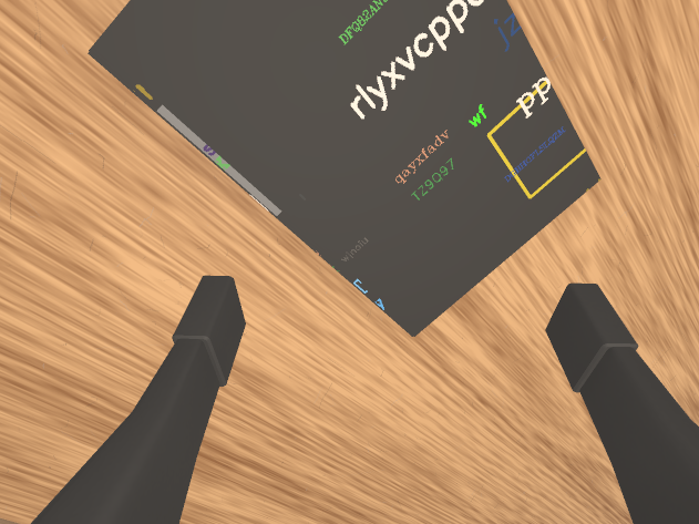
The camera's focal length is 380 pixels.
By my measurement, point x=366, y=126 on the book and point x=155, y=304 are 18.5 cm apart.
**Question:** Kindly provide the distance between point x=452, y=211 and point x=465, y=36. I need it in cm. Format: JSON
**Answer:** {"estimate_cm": 9.5}

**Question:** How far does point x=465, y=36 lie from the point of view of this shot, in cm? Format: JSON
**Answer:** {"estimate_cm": 19.5}

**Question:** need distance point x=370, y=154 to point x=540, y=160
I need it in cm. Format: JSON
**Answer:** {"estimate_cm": 10.9}

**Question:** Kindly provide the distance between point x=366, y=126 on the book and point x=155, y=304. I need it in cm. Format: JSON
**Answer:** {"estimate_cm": 18.5}

